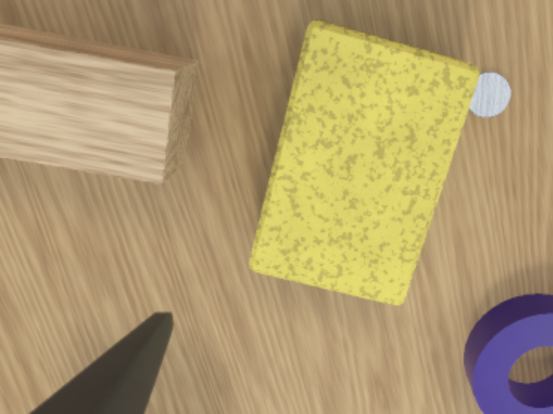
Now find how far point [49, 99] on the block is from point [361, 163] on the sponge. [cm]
11
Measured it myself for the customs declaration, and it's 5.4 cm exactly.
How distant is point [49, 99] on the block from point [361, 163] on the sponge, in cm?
5.4
